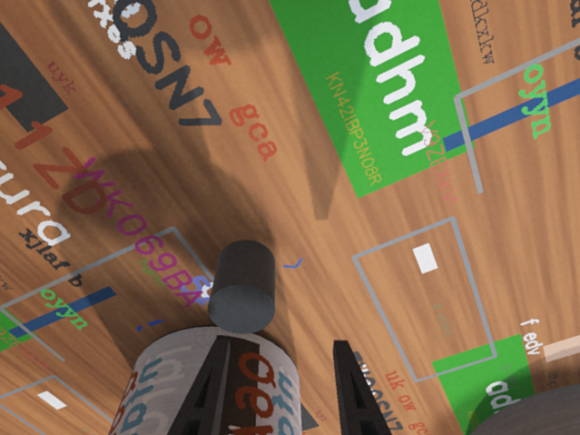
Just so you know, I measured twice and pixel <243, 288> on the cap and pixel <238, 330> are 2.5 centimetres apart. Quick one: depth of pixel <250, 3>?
13.6 centimetres

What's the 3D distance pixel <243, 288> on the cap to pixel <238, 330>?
2.5 centimetres

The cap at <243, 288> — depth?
15.9 centimetres

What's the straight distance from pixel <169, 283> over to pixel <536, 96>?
19.1 centimetres

